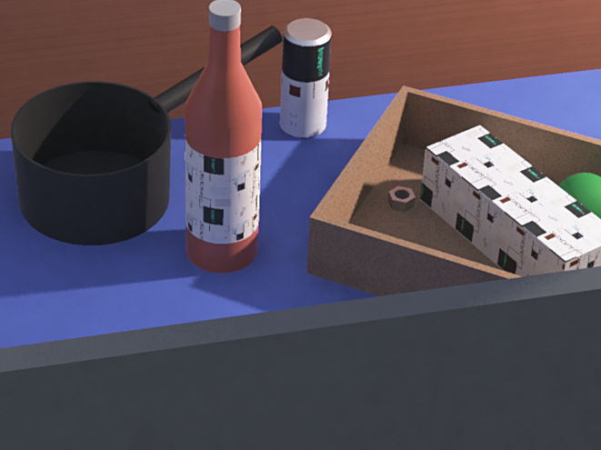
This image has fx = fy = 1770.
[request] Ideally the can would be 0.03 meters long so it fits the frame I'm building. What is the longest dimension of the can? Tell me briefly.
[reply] Probably 0.14 meters.
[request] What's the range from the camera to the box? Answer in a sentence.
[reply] The depth is 1.81 meters.
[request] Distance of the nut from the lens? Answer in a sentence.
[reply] The nut sits about 1.94 meters away.
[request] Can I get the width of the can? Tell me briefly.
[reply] About 0.05 meters across.
